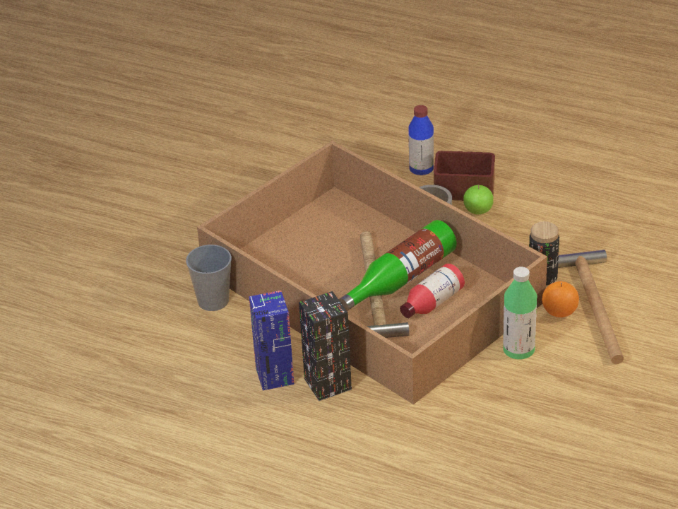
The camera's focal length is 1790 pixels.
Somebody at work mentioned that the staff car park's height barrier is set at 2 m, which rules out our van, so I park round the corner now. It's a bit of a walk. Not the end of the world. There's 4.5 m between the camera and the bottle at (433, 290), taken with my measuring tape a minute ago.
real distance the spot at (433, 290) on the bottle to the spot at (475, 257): 0.21 m
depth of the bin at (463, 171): 4.96 m
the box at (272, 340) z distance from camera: 4.25 m
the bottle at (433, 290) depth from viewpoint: 4.5 m
